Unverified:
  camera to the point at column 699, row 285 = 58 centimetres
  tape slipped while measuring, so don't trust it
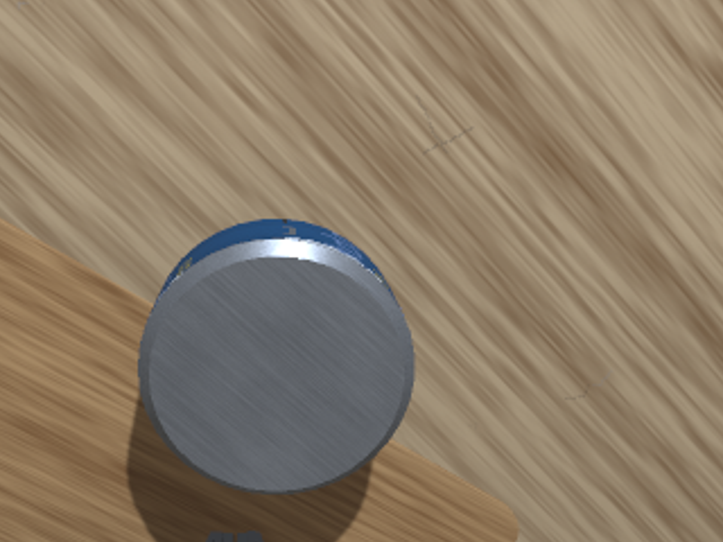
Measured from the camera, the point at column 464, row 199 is 25.2 centimetres away.
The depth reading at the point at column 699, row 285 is 27.2 centimetres.
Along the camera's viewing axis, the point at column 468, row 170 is 24.9 centimetres out.
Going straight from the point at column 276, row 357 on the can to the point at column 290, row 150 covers 6.9 centimetres.
